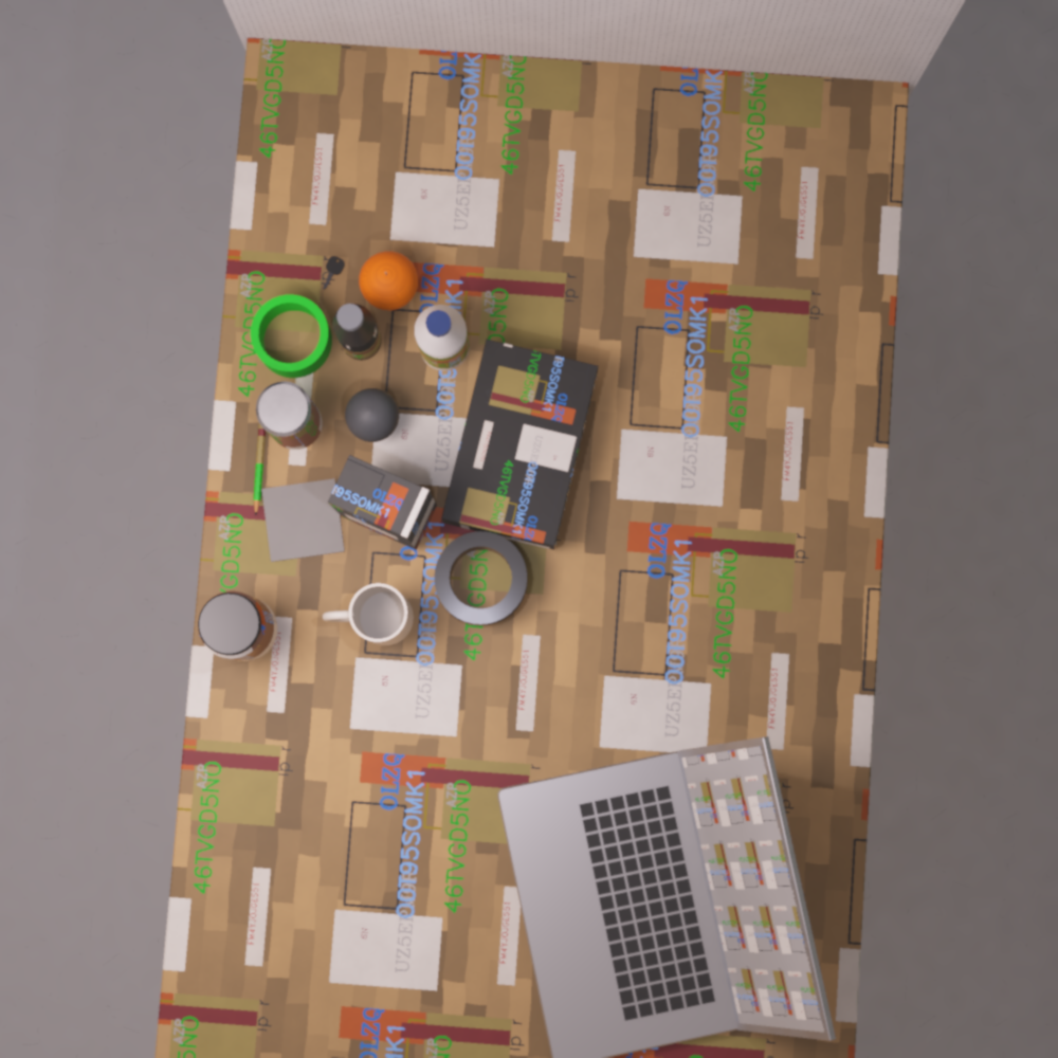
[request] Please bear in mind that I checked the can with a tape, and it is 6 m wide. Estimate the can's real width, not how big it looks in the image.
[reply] I think there's been a mix-up: it looks like 6 cm, not 6 m.
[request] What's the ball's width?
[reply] 6 cm
